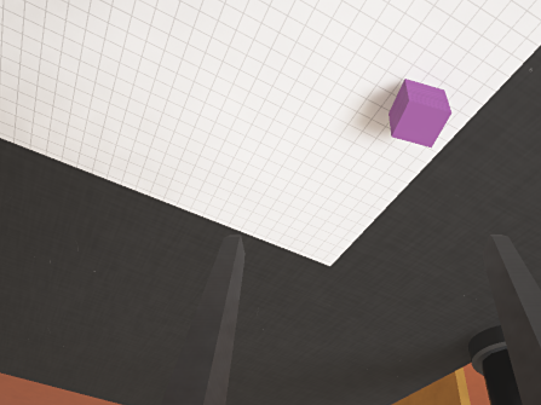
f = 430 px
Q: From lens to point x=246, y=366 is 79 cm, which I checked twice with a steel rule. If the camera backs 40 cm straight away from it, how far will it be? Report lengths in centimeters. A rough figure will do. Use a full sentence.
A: That comes to 119 cm.
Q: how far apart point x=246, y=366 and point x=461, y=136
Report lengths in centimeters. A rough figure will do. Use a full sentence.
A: Going straight from point x=246, y=366 to point x=461, y=136 covers 57 cm.
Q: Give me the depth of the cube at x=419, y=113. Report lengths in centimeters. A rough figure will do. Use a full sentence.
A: The camera is separated from the cube at x=419, y=113 by 34 cm.
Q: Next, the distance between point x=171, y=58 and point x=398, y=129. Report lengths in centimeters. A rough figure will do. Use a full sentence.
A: The straight-line distance between point x=171, y=58 and point x=398, y=129 is 21 cm.
